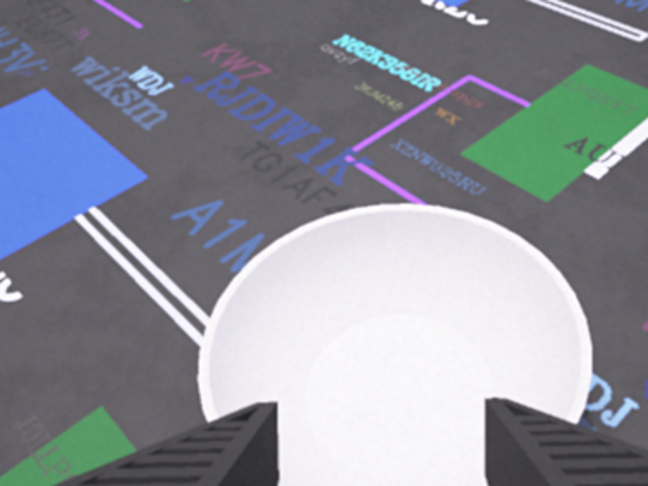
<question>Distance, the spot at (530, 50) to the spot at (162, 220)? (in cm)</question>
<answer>Around 22.9 cm.</answer>
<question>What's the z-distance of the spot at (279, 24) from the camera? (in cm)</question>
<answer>Around 45.3 cm.</answer>
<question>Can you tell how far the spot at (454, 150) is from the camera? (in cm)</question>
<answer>Around 34.5 cm.</answer>
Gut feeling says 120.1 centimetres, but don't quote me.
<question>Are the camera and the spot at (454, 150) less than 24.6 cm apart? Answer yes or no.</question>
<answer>No.</answer>
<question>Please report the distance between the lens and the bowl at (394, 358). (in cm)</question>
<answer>Around 25.9 cm.</answer>
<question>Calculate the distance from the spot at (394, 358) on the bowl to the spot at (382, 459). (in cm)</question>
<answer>Around 4 cm.</answer>
